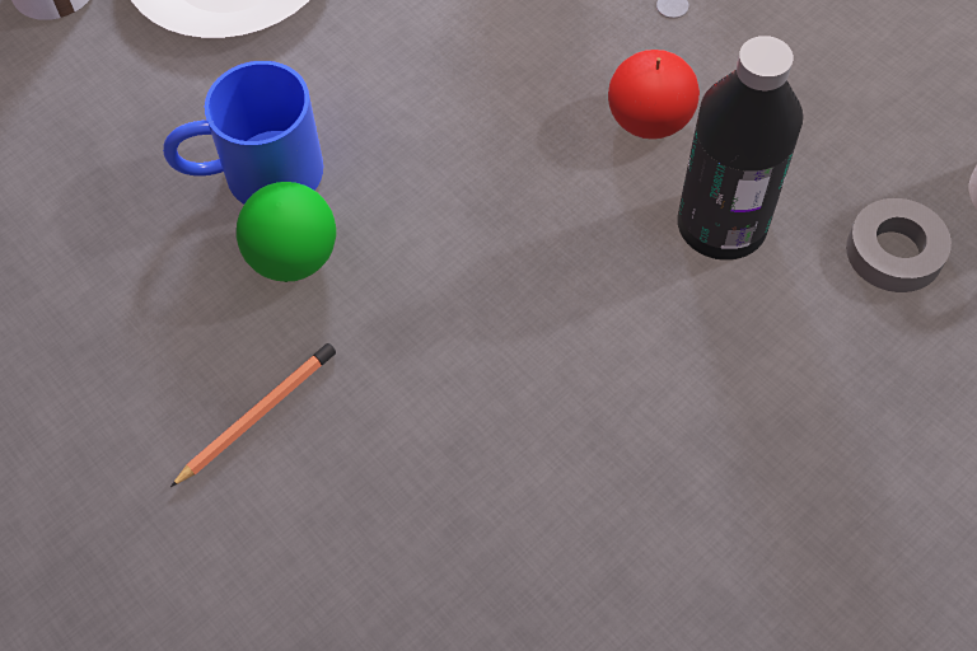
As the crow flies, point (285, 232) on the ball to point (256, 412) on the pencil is 12 centimetres.
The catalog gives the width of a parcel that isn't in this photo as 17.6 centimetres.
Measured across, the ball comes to 6.5 centimetres.
